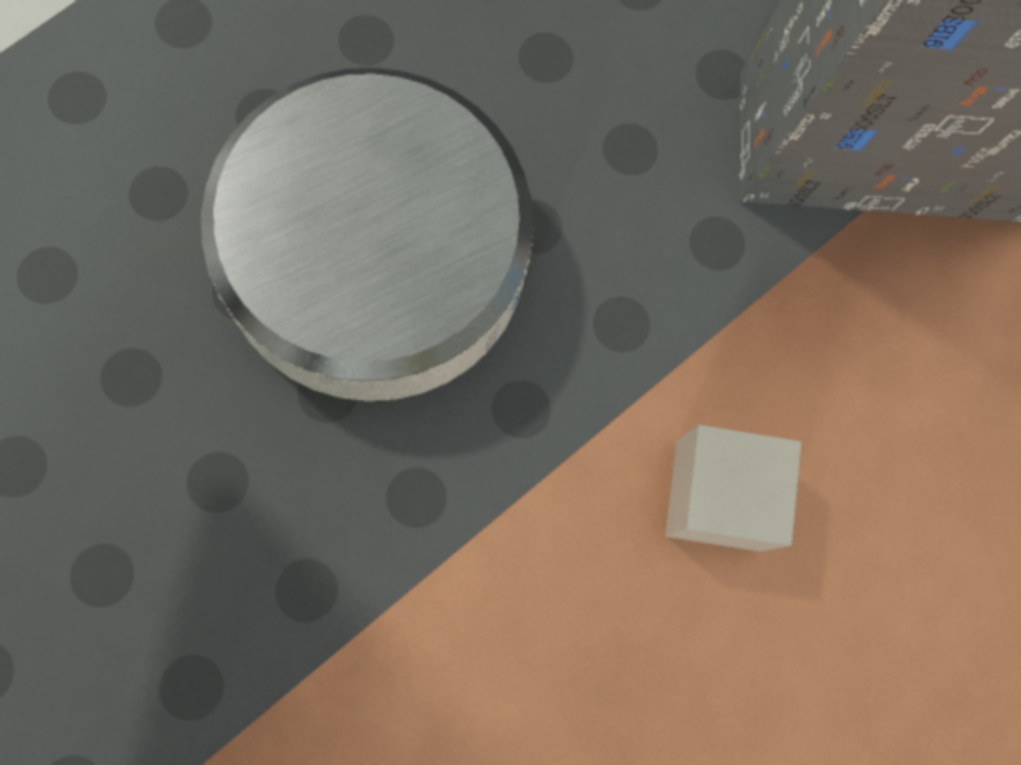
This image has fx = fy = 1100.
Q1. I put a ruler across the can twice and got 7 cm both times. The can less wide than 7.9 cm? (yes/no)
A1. Yes

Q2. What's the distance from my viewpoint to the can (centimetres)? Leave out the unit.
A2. 23.2

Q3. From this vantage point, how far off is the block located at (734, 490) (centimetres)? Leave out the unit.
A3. 23.2

